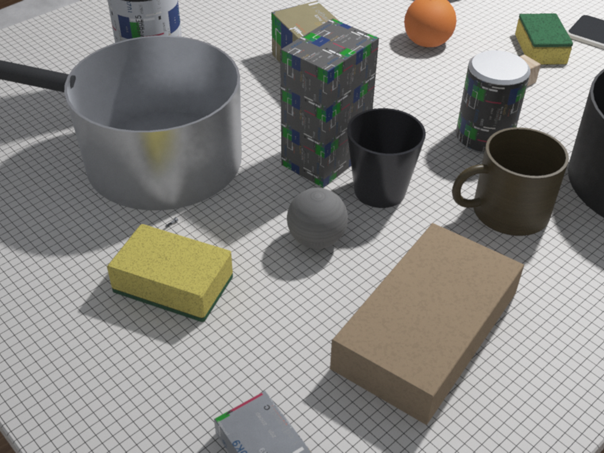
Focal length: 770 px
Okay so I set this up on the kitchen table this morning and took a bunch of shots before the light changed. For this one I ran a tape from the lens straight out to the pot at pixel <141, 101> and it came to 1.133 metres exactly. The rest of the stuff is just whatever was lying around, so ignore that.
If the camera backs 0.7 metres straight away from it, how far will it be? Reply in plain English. That comes to 1.833 metres.
